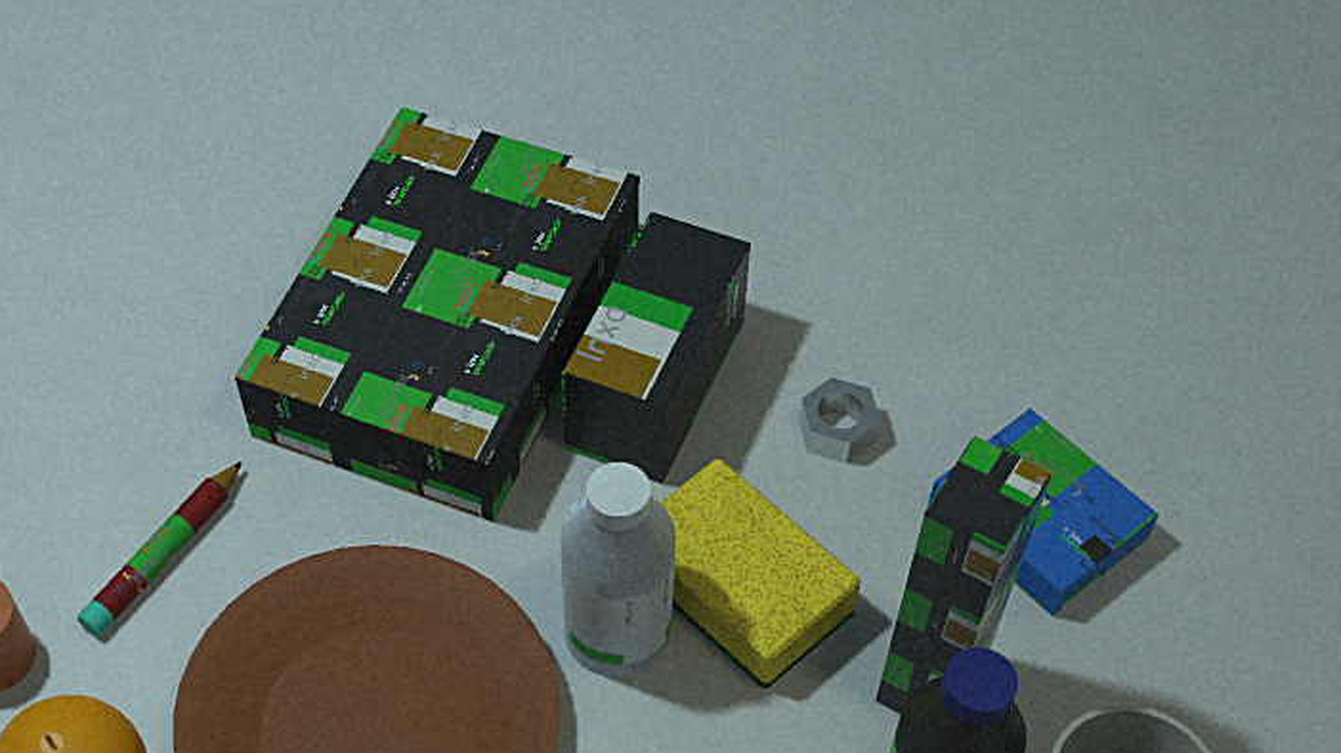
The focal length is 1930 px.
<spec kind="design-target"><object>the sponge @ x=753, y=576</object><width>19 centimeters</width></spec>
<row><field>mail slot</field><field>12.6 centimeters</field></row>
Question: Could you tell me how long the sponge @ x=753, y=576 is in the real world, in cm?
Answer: roughly 10.9 centimeters

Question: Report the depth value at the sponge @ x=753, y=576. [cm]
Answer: roughly 98.7 centimeters

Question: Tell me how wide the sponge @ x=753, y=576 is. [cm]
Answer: roughly 7.5 centimeters

